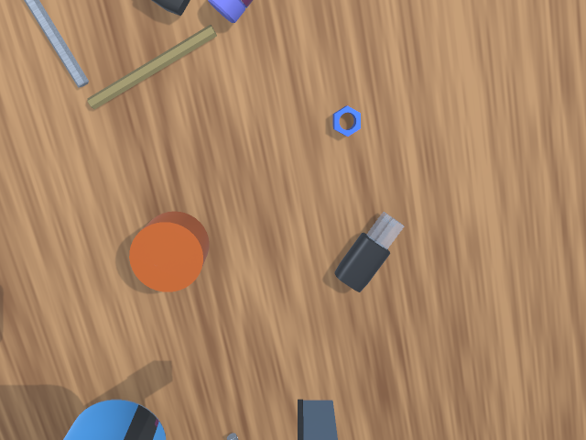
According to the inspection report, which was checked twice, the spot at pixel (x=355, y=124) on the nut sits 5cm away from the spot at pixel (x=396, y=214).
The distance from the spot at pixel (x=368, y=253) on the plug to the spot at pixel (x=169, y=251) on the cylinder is 9.2cm.
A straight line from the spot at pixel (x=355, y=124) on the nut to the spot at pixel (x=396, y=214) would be 5cm long.
